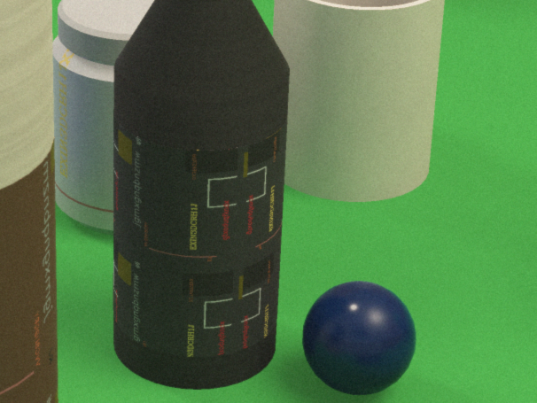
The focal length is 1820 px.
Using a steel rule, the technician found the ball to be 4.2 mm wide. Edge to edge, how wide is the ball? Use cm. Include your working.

4.2 mm can't be right, so I'll go by the picture.
Distance ≈ 67.5 cm
Edge pixels: (302, 337), (416, 337)
Apparent size = 416 - 302 = 114 px
Actual size = distance · apparent size / focal length = 67.5 · 114 / 1820 = 4.2 cm
